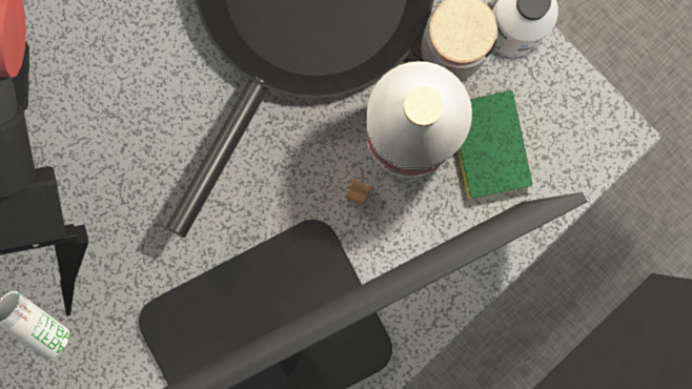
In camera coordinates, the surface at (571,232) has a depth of 85.5 in.
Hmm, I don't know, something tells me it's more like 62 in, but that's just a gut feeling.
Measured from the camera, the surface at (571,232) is 85.5 in away.
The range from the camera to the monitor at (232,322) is 51.7 in.
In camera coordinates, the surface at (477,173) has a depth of 50.7 in.
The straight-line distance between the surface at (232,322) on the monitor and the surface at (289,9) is 12.6 in.
